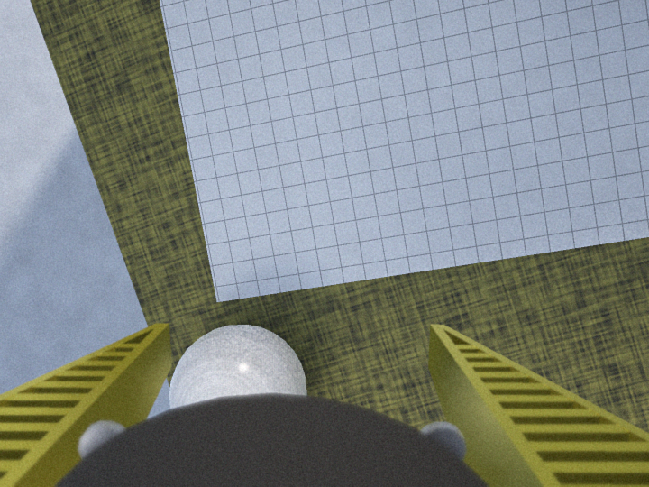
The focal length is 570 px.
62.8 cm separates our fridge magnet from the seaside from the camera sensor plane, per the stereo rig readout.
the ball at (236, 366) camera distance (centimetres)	21.5
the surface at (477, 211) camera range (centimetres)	24.4
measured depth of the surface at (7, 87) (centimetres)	113
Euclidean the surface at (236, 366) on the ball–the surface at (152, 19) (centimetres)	16
